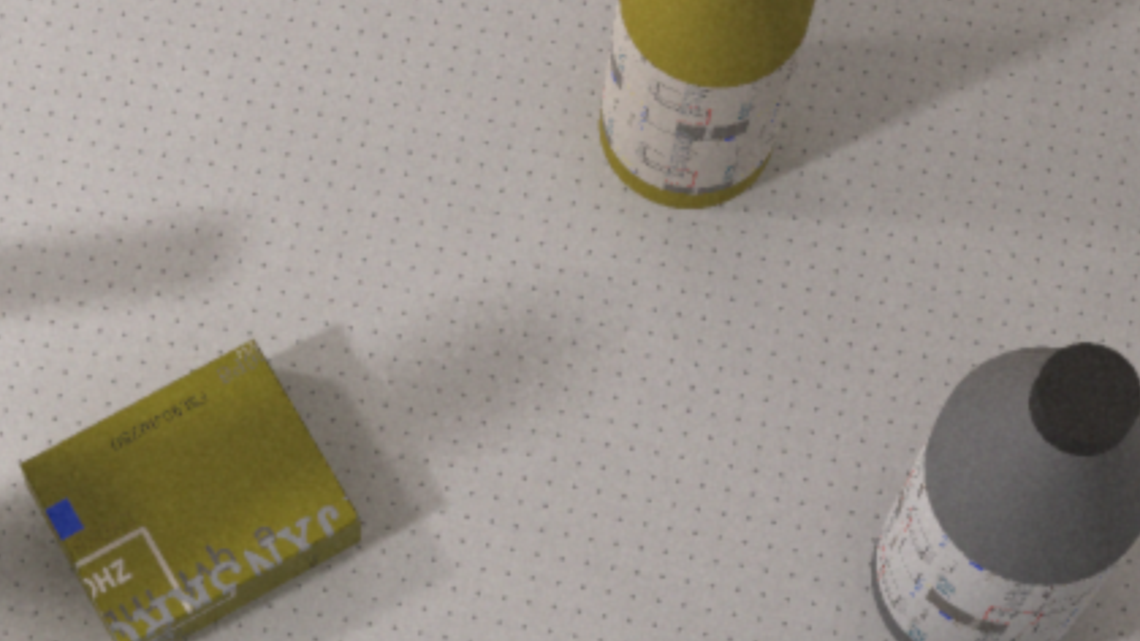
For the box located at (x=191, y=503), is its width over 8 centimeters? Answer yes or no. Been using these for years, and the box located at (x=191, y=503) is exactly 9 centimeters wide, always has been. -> yes
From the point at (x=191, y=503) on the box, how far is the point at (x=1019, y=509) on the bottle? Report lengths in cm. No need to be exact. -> 28
